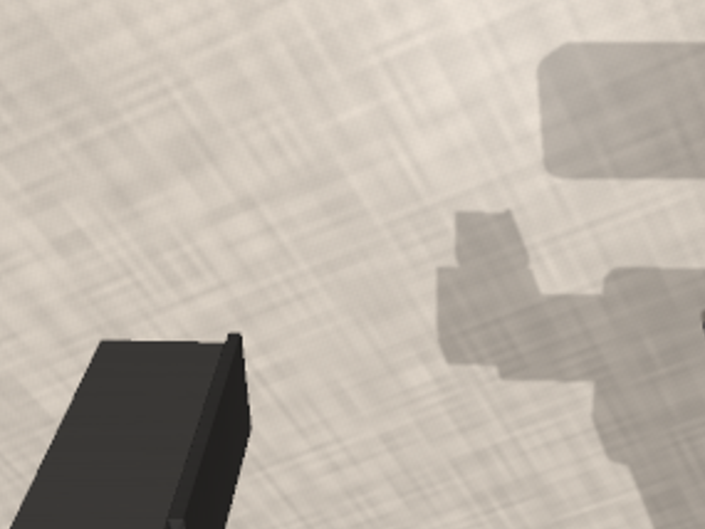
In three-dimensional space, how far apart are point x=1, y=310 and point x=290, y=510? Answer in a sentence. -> That's roughly 115 millimetres.
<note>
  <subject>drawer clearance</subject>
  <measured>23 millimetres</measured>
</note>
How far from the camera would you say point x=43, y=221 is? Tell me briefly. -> 327 millimetres, roughly.
